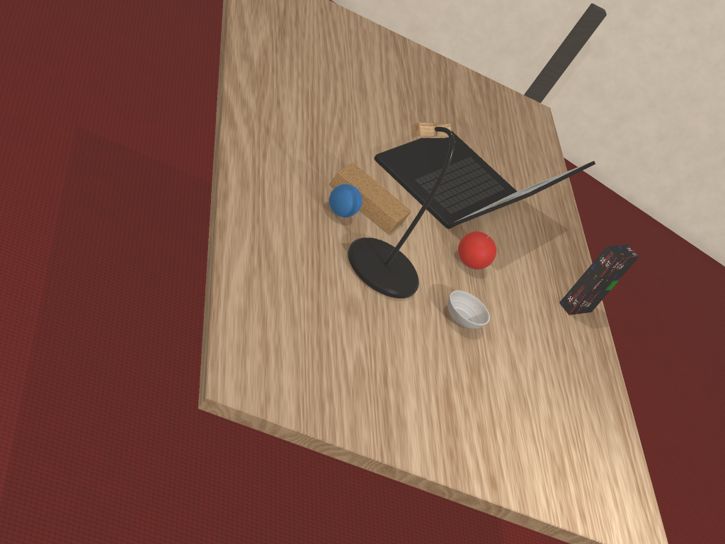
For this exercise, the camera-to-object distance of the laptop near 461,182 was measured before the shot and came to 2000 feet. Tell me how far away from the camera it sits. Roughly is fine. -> About 11 feet, going by the photo. Is 2000 feet a typo?
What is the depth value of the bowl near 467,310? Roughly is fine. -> roughly 9 feet
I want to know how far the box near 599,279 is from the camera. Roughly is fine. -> roughly 10 feet
